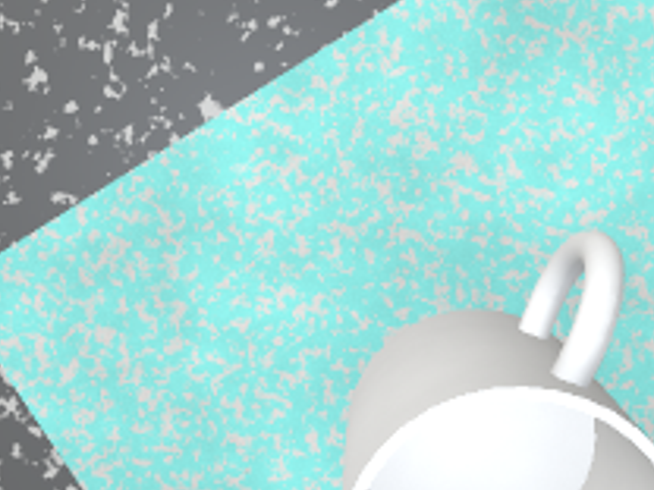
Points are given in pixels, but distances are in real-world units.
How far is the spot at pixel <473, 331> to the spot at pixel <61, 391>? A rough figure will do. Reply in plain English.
A string stretched from the spot at pixel <473, 331> to the spot at pixel <61, 391> would measure 6 inches.
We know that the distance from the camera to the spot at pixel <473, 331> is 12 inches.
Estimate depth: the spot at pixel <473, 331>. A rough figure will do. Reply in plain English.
The range from the camera to the spot at pixel <473, 331> is 12 inches.
